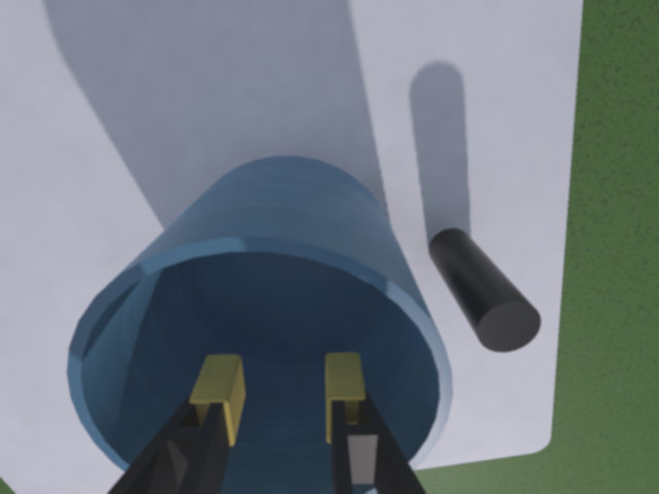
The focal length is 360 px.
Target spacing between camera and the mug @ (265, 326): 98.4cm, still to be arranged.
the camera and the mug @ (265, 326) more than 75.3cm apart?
no
